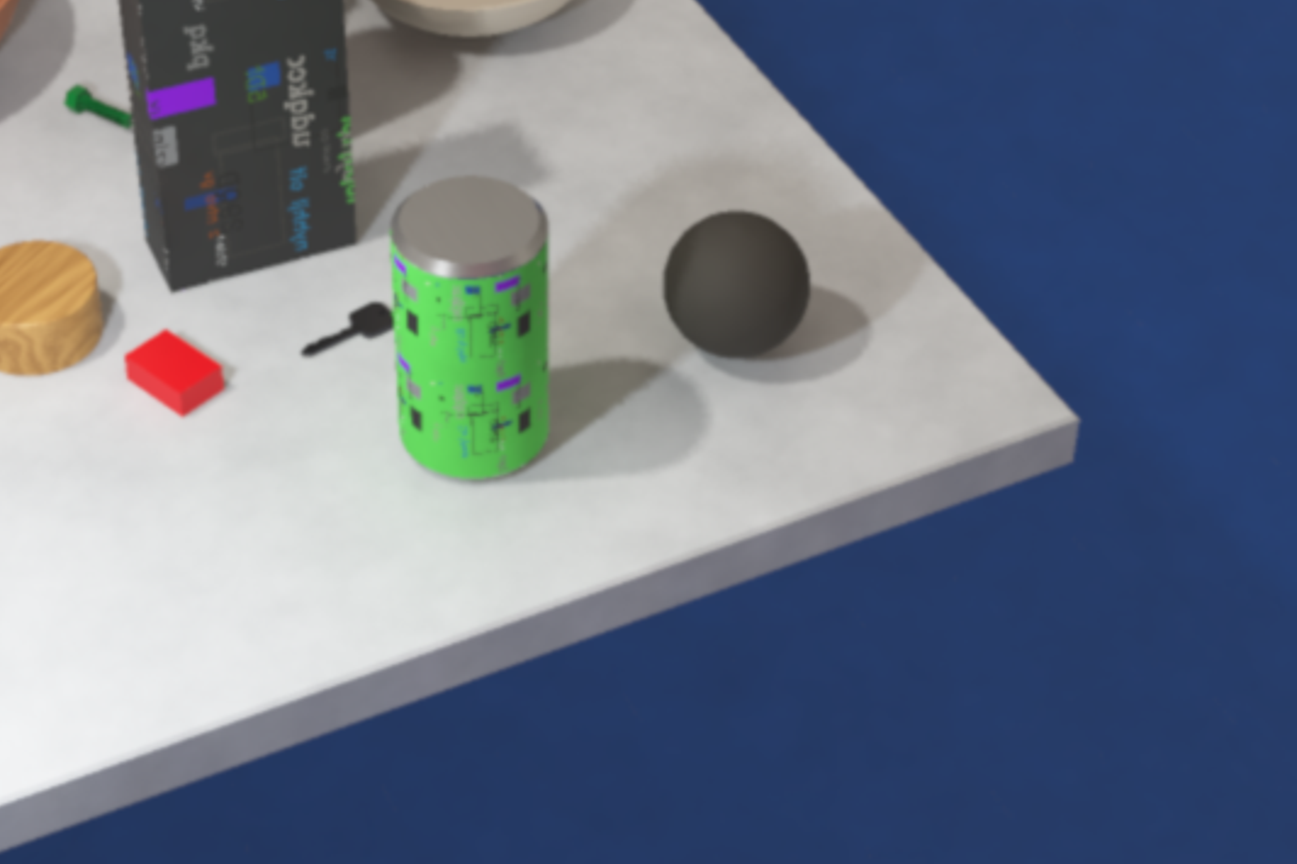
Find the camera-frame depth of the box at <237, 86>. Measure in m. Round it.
1.3m
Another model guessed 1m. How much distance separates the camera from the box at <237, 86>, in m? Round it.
1.3m
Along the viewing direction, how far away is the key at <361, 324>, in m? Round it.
1.3m
